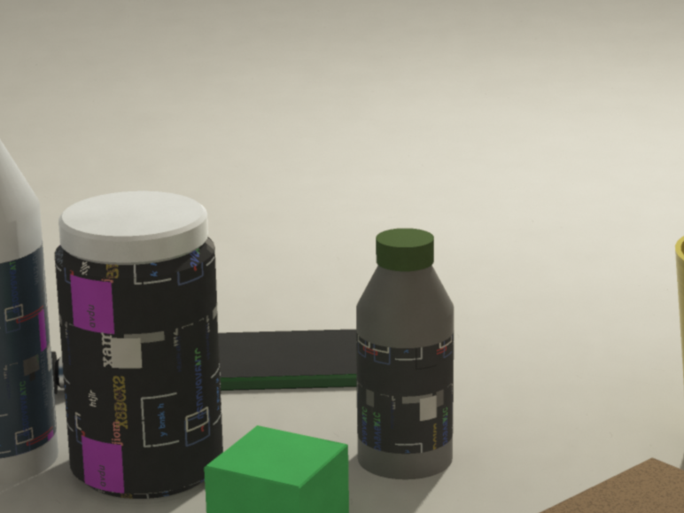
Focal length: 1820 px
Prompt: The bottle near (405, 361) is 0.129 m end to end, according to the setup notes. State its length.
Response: 0.129 m.

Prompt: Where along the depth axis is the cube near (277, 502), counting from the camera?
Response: About 0.827 m.

